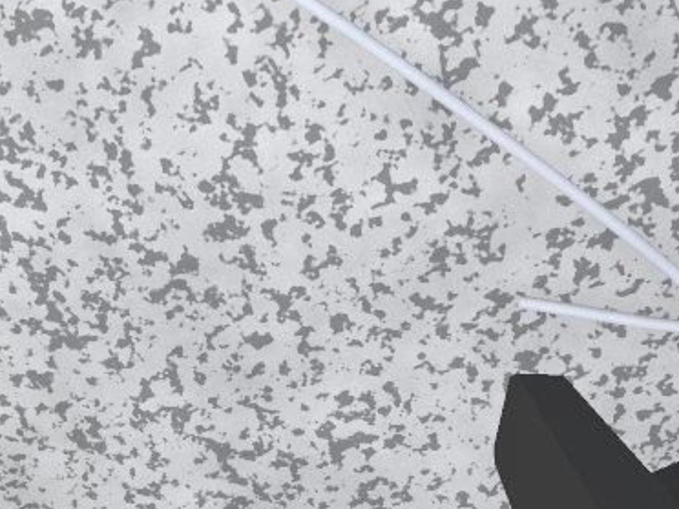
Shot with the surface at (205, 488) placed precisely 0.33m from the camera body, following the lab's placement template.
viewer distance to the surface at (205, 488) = 0.33m
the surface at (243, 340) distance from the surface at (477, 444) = 0.11m
